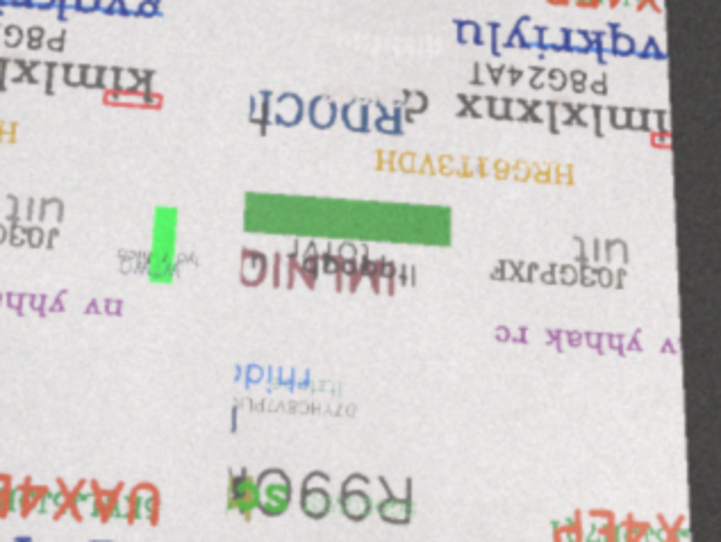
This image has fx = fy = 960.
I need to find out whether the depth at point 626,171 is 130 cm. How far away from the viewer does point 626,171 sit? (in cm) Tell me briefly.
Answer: About 25.8 cm.
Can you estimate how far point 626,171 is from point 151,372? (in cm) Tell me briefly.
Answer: Around 13.1 cm.
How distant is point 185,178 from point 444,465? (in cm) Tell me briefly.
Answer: approx 9.4 cm
